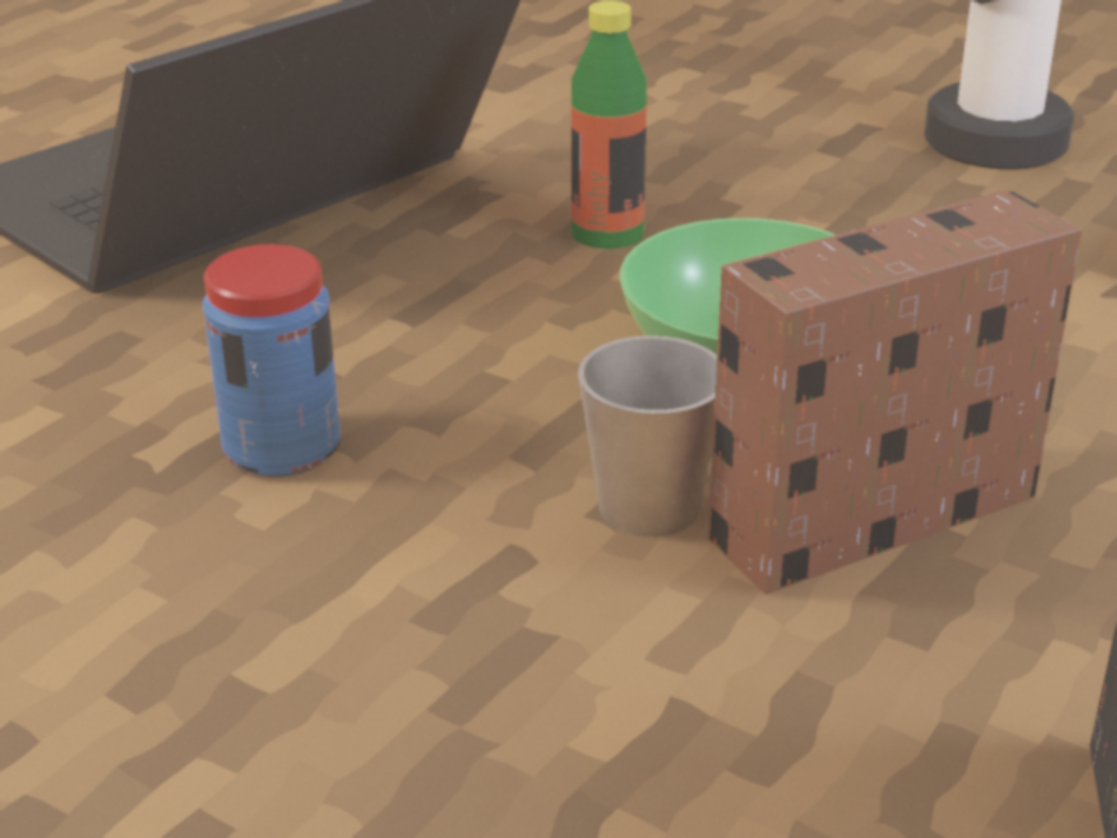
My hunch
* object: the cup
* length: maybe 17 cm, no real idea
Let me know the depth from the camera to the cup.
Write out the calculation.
True size ~ 11.8 cm
Edges: (647, 337), (647, 537)
Size in the image = 537 - 337 = 200 px
Focal length ~ 1710 px
Depth = focal length * true size / size in the image = 1710 * 11.8 / 200 = 100.9 cm
